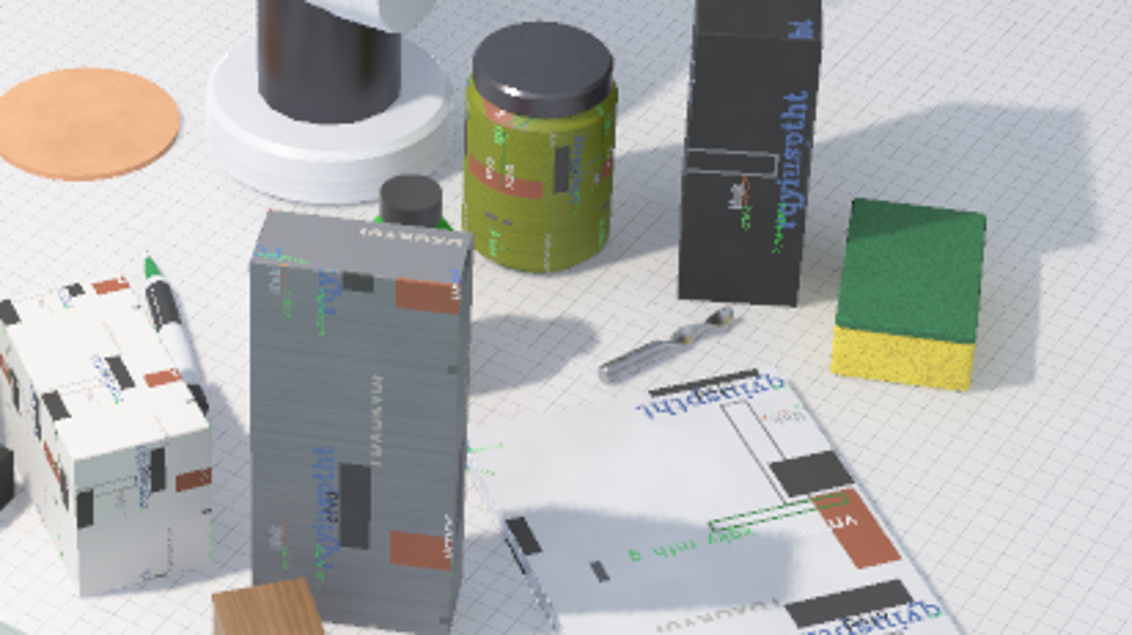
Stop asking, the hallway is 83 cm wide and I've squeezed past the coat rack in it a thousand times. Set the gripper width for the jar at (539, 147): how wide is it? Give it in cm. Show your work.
Depth ≈ 174.7 cm
Edge pixels: (466, 144), (615, 149)
Apparent size = √((615 - 466)² + (149 - 144)²) = 149 px
Focal length ≈ 3440 px
True size = depth · apparent size / focal length = 174.7 · 149 / 3440 = 7.6 cm
